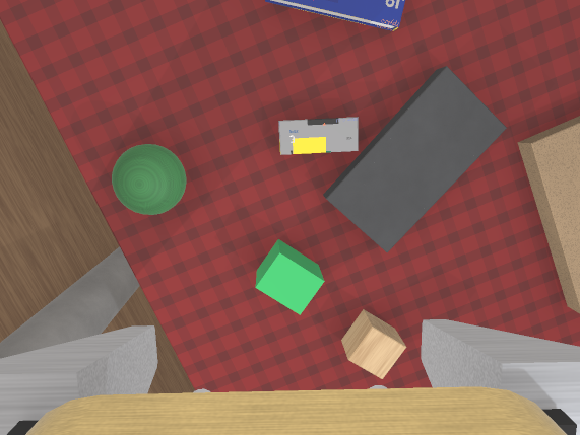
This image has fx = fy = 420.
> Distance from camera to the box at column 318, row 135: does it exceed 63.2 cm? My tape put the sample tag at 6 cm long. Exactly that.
no
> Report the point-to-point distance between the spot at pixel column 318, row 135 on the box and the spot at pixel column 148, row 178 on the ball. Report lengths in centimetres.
16.3
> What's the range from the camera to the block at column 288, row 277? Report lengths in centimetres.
40.8
